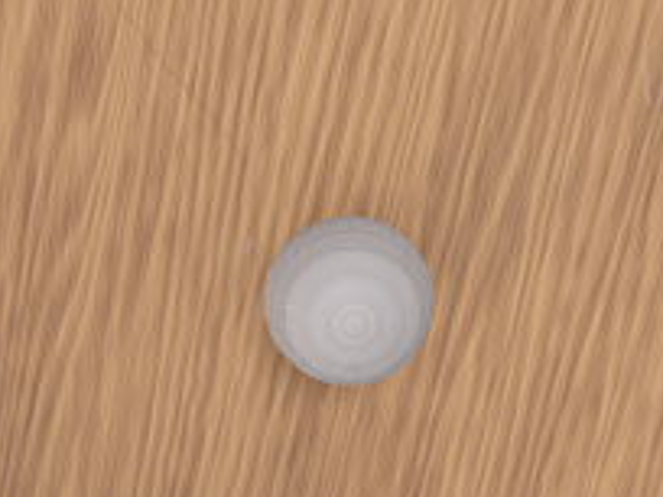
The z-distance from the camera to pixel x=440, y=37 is 0.347 meters.
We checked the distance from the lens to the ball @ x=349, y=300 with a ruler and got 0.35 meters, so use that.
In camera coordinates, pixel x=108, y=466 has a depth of 0.402 meters.
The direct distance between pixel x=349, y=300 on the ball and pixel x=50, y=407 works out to 0.099 meters.
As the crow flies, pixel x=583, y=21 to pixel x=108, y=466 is 0.176 meters.
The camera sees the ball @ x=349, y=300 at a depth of 0.35 meters.
